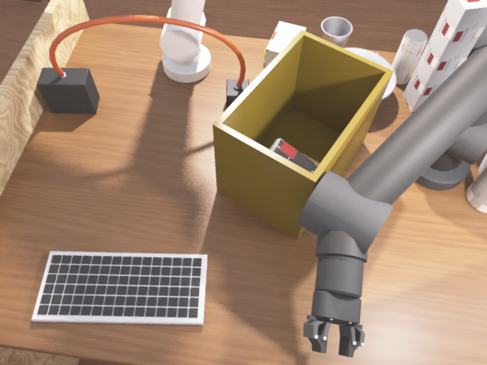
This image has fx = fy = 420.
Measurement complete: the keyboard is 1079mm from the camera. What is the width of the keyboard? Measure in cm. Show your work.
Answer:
Distance from the camera = 107.9 cm (given)
Opposite edges: (118, 323), (120, 252)
Span in the image = sqrt((120 - 118)**2 + (323 - 252)**2) = 71 px
Real span = distance from the camera * span in the image / focal length = 107.9 * 71 / 420 = 18.2 cm
